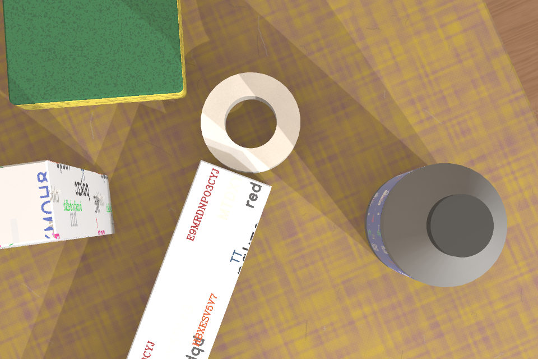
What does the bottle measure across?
63mm
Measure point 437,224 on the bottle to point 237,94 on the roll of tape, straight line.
184mm
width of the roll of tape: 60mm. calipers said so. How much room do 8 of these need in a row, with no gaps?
480mm
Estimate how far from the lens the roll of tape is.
617mm
